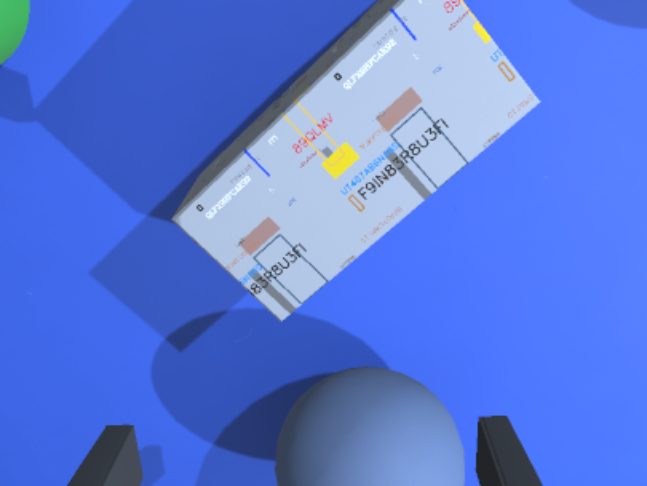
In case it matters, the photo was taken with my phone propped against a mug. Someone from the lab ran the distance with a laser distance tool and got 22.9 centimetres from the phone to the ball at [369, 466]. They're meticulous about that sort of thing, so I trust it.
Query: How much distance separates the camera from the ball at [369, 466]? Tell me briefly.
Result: It's 22.9 centimetres away.
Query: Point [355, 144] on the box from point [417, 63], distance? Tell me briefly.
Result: 3 centimetres
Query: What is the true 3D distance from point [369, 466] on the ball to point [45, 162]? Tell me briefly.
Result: I get 17.5 centimetres.
